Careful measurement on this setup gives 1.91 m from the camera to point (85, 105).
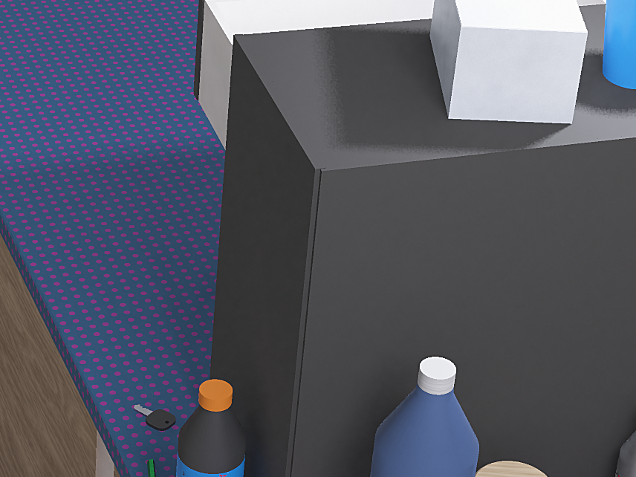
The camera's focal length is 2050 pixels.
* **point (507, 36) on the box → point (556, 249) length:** 0.15 m.
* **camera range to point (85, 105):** 1.91 m.
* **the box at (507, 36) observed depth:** 1.24 m.
